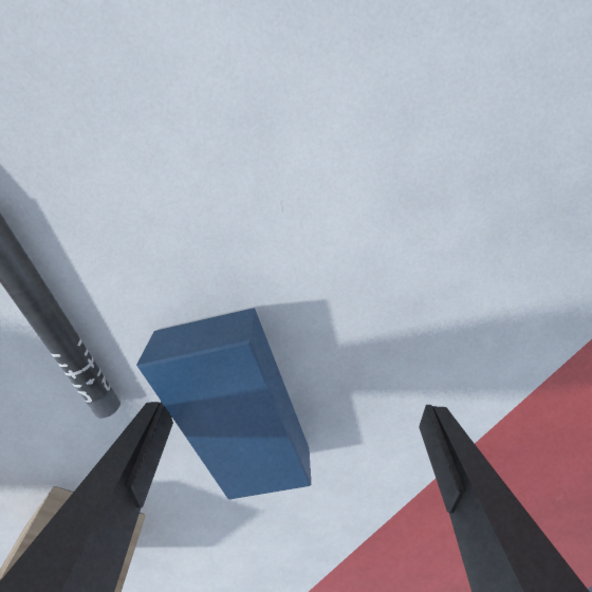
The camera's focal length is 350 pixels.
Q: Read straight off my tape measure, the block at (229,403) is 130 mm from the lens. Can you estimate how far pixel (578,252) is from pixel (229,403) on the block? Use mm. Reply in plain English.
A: 137 mm
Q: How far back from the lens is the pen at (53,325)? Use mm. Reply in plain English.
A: The camera is 124 mm from the pen at (53,325).
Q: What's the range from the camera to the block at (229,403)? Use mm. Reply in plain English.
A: 130 mm.
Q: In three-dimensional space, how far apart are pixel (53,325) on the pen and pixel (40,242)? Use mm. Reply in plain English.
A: I get 29 mm.
